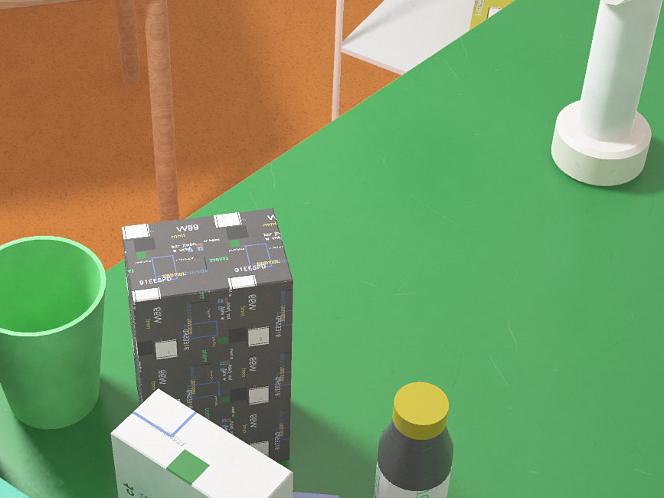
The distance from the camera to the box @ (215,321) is 79.1 cm.
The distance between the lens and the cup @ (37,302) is 91.4 cm.
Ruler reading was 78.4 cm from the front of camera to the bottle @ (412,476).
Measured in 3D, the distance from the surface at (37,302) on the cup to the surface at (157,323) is 16.3 cm.
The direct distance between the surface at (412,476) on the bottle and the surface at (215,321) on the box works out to 14 cm.
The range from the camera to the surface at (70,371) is 86.8 cm.
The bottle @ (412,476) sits 78.4 cm from the camera.
